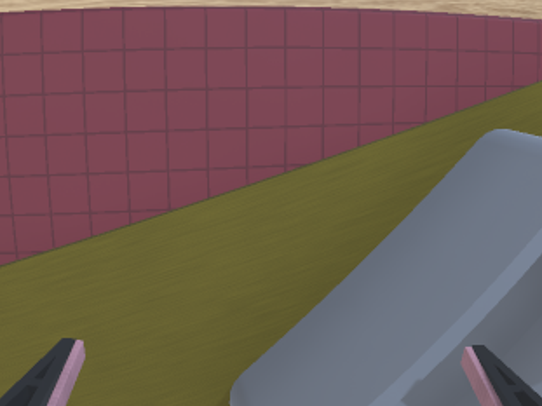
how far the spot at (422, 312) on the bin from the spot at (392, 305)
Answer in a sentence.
That's roughly 0.015 meters.
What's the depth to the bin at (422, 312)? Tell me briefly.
Estimated at 0.177 meters.
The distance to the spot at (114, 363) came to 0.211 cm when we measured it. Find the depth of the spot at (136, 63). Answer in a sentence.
It's about 0.188 meters away.
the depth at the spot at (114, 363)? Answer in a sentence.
I think there's been a mix-up: it looks like 0.211 meters, not 0.211 cm.
